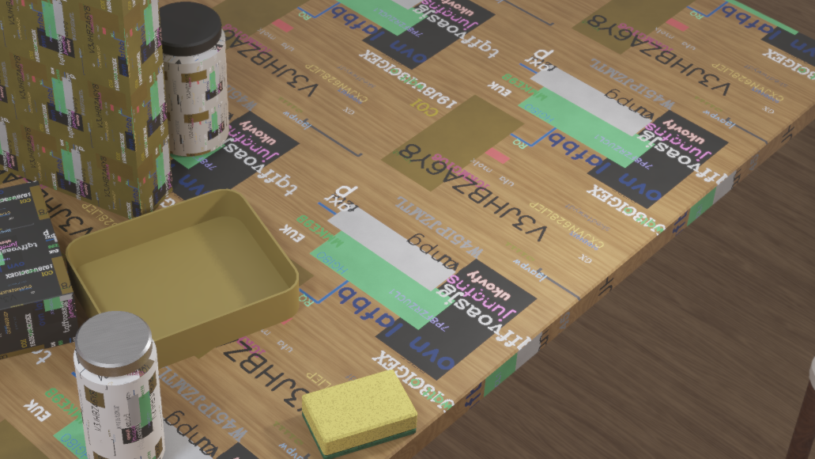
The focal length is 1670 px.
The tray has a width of 0.2 metres.
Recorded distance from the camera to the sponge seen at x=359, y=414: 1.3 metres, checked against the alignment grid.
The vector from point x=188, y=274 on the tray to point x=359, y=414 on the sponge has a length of 0.2 metres.
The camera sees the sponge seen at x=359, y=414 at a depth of 1.3 metres.
